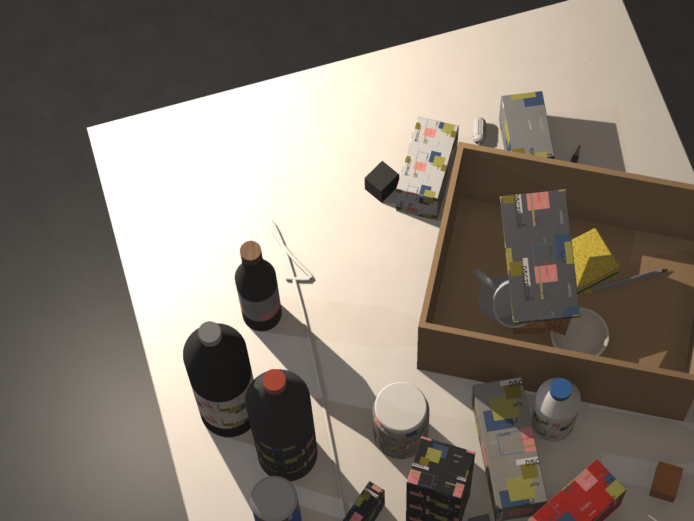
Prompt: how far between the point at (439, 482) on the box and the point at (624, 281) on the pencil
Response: 0.51 m

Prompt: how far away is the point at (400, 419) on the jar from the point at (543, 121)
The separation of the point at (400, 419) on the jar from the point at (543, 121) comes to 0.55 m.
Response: 0.55 m

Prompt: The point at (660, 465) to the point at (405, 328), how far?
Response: 0.43 m

